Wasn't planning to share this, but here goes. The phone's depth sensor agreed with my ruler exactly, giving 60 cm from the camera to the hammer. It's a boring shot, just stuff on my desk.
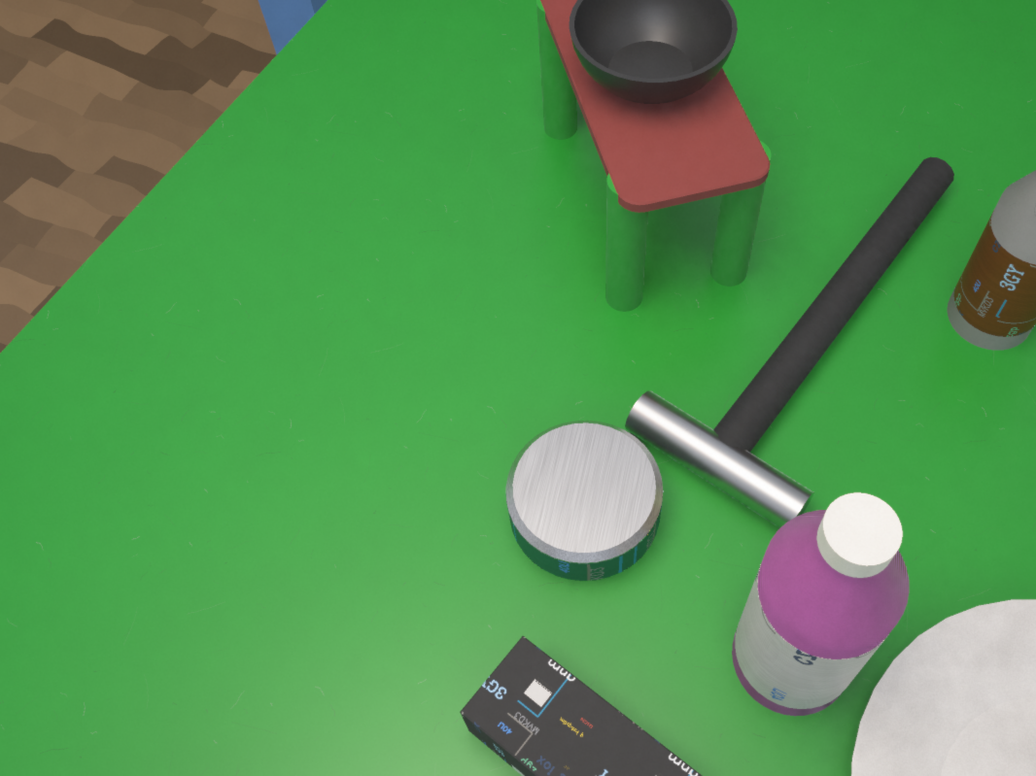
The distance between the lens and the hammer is 60 cm.
